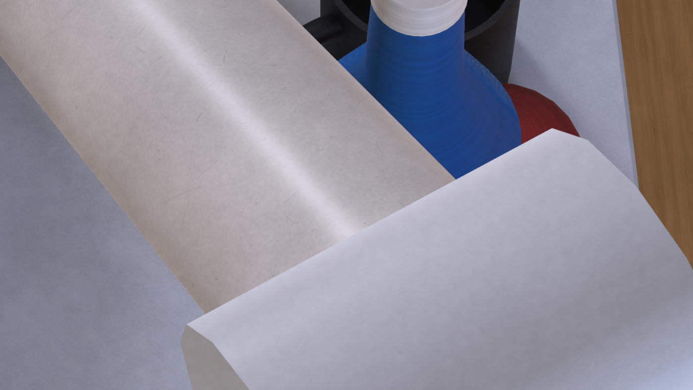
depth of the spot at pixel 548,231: 0.513 metres.
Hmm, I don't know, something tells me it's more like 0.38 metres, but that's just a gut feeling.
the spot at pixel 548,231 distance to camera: 0.513 metres.
